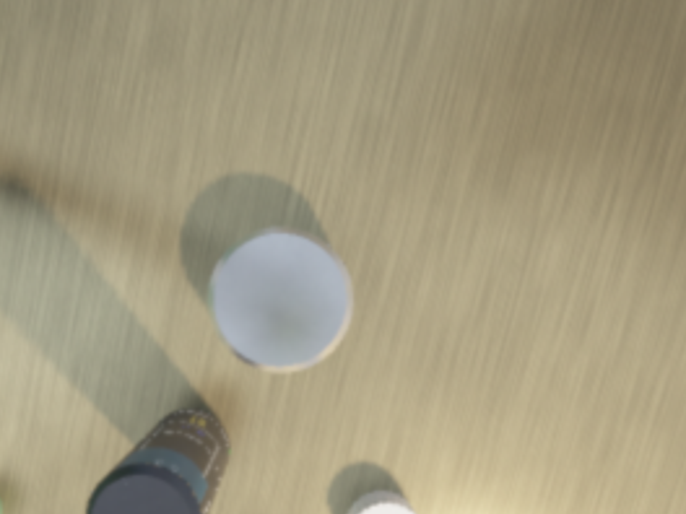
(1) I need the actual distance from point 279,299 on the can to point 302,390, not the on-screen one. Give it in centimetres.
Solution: Approximately 7 centimeters
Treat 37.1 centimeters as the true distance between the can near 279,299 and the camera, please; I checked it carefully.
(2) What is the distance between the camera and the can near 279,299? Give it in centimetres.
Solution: 37.1 centimeters
